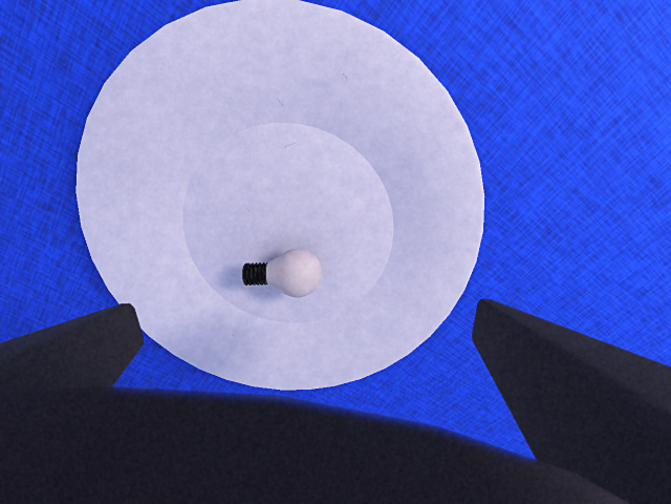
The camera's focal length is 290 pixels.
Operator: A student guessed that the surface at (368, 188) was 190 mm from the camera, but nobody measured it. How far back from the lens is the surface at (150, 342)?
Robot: Its depth is about 216 mm.
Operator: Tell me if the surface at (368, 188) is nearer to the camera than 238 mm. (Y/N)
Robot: Y
